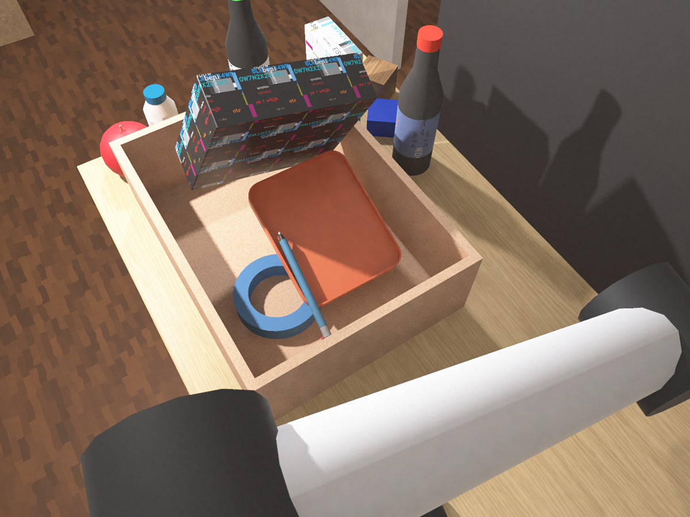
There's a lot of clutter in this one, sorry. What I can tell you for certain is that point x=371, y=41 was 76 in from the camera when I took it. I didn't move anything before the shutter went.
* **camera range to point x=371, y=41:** 76 in
